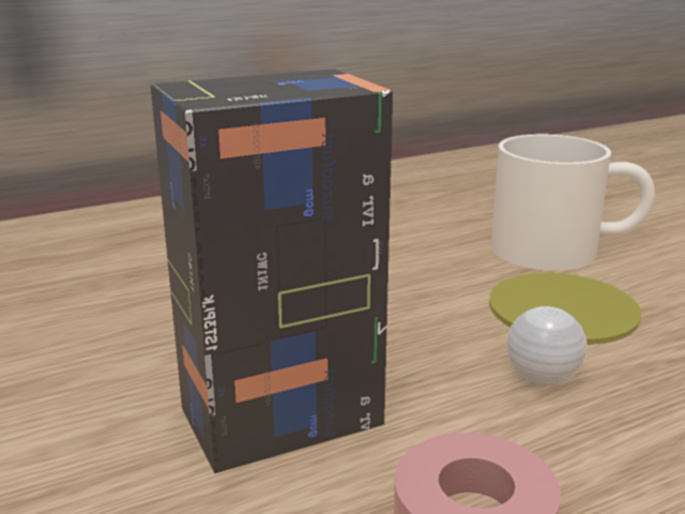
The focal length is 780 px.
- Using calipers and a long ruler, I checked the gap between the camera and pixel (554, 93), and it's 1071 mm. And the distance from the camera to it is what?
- 1071 mm.
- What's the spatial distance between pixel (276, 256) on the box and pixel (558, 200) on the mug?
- Approx. 304 mm.
